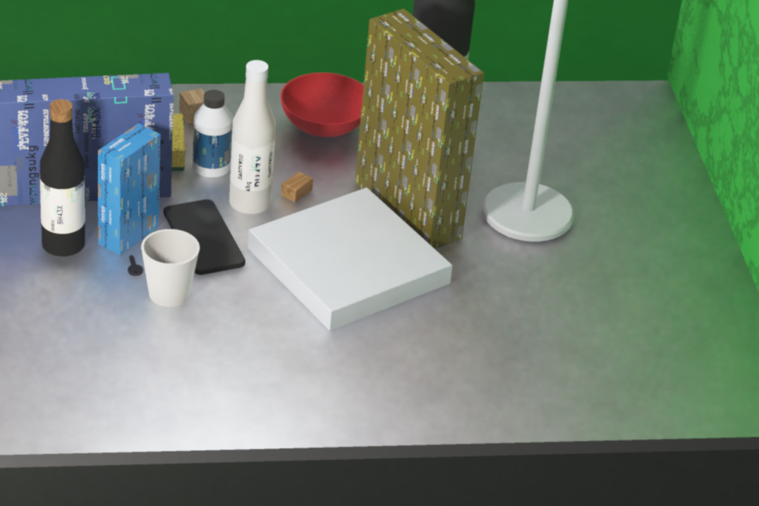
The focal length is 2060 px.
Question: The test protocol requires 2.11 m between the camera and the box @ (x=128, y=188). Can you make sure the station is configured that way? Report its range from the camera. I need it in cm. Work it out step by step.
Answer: True size ≈ 17.1 cm
Endpoints: (129, 130), (129, 248)
Apparent size = 248 - 130 = 118 px
Depth = focal length × true size / apparent size = 2060 × 17.1 / 118 = 298.5 cm
